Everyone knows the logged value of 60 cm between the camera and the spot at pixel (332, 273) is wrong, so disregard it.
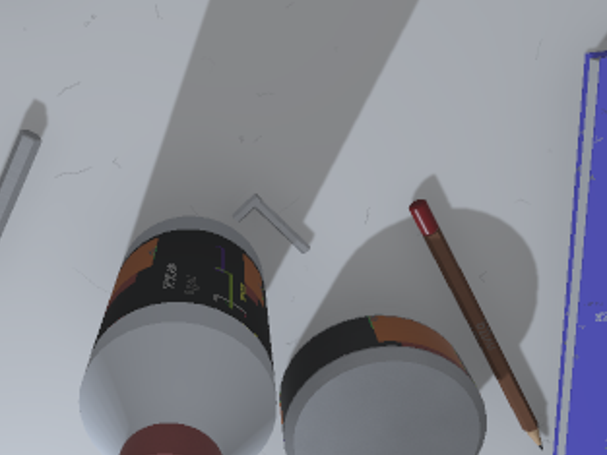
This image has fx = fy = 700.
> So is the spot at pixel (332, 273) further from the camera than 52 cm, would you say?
no
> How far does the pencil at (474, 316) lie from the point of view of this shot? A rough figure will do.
about 31 cm
